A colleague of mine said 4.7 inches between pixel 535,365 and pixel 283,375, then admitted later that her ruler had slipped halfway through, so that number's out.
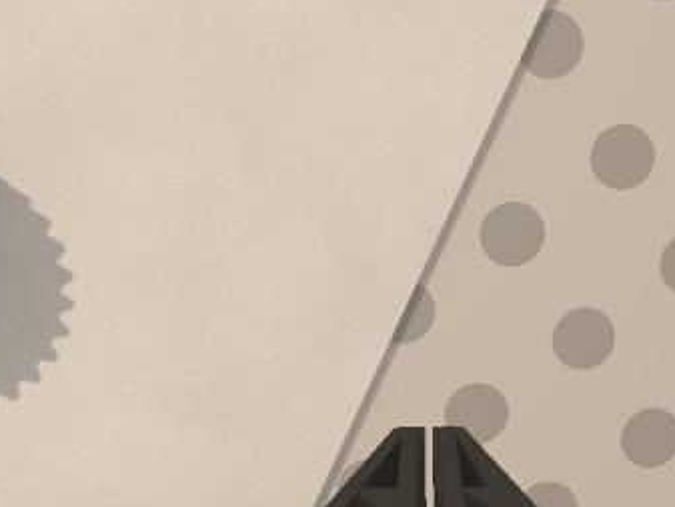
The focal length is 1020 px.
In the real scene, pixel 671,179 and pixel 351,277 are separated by 2.6 inches, point to point.
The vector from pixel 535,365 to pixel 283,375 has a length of 1.9 inches.
